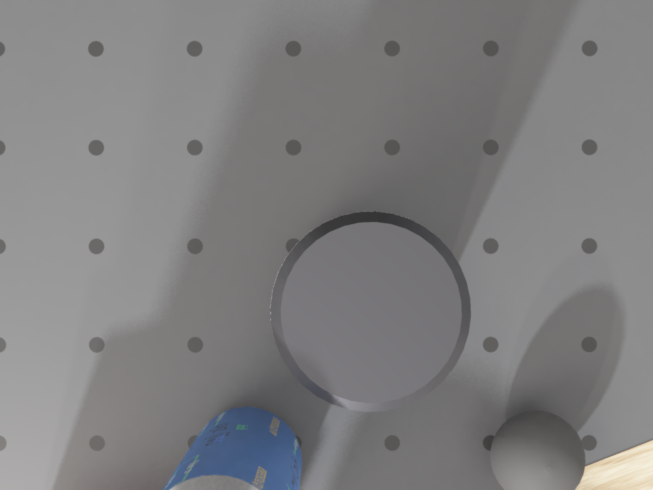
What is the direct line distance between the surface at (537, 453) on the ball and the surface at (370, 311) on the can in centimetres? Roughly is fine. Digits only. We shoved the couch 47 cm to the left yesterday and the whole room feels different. 12
